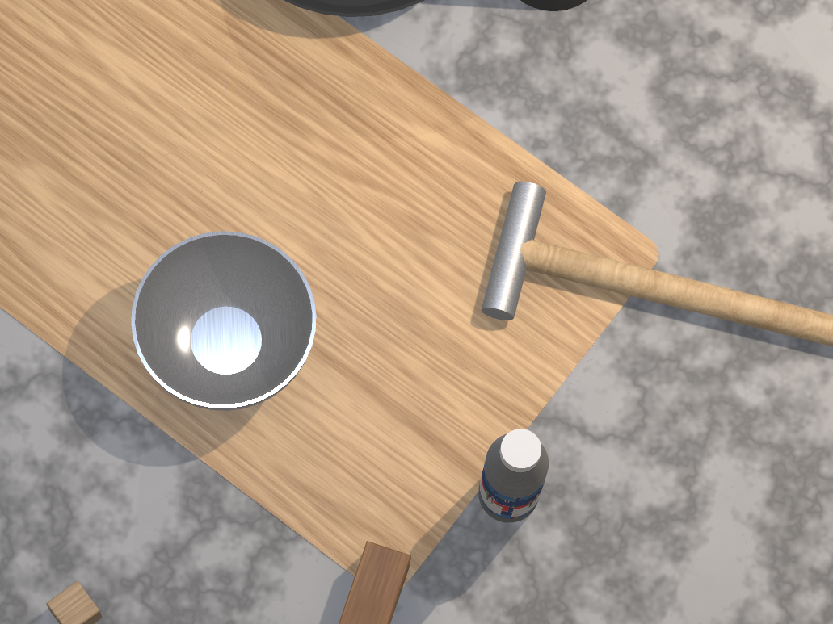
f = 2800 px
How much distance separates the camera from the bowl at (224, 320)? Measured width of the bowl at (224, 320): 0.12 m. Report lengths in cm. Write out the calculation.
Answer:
True span = 12.0 cm (from the question)
Endpoints: (159, 384), (288, 256)
Apparent span = √((288 - 159)² + (384 - 256)²) = 182 px
Distance = focal length × true span / apparent span = 2800 × 12.0 / 182 = 184.6 cm
